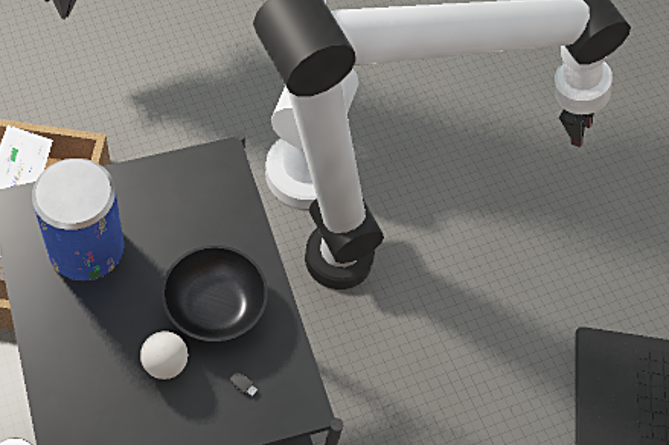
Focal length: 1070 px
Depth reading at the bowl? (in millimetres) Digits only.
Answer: 1020
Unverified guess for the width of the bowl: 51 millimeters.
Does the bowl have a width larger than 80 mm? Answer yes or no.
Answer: Yes.
